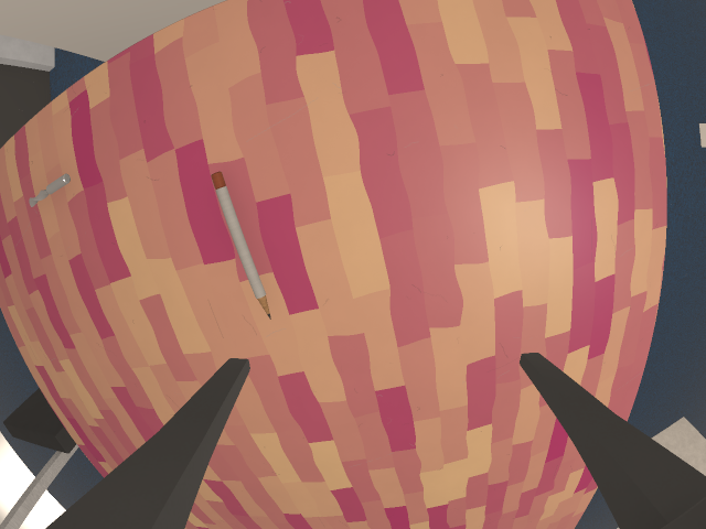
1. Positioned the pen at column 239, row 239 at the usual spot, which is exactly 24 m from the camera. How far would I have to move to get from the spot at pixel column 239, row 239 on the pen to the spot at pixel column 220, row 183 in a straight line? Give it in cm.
4.6 cm
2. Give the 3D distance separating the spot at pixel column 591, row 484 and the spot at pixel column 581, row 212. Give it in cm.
50.3 cm
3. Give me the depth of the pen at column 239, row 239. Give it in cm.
That 24 m doesn't fit this picture. I'd estimate 24.2 cm.
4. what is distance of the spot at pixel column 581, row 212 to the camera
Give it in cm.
24 cm
